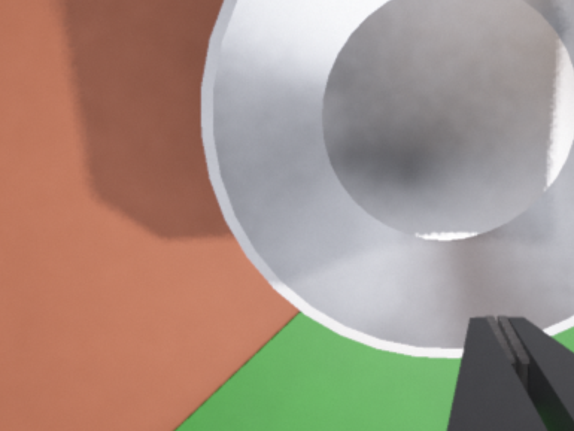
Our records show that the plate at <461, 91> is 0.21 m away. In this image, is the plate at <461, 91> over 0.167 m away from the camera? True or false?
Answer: True.
